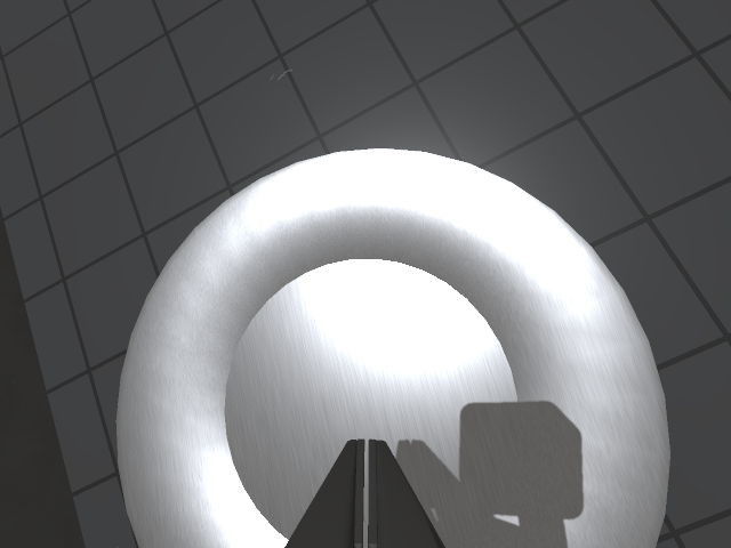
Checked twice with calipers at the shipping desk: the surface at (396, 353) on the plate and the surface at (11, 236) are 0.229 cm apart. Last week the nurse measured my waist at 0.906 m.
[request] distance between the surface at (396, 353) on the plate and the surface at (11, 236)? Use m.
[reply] That 0.229 cm doesn't fit this picture. I'd estimate 0.229 m.
